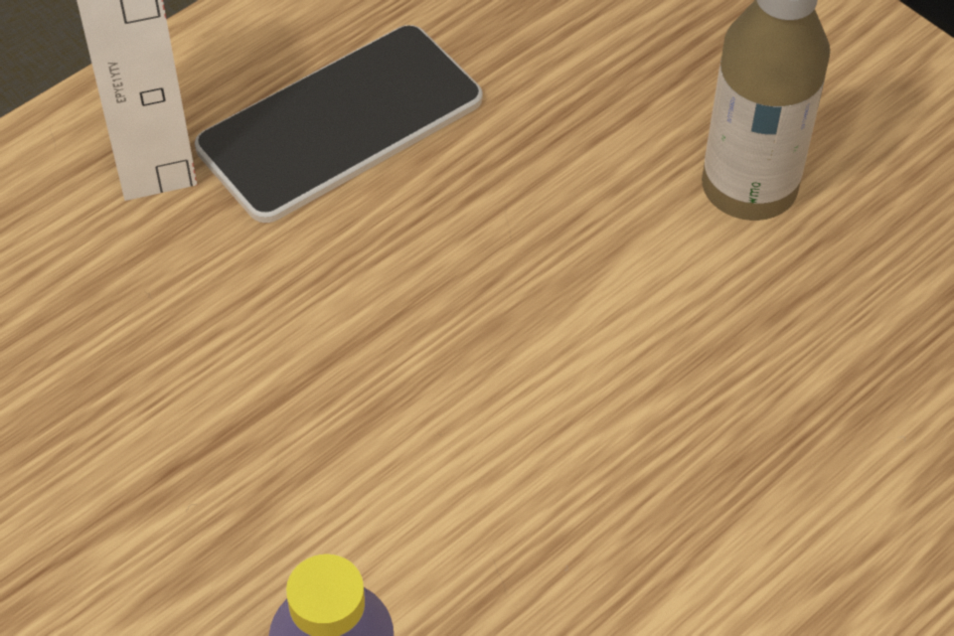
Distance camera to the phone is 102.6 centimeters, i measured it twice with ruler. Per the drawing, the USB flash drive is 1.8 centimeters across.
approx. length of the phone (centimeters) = 15.5
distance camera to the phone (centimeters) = 102.6
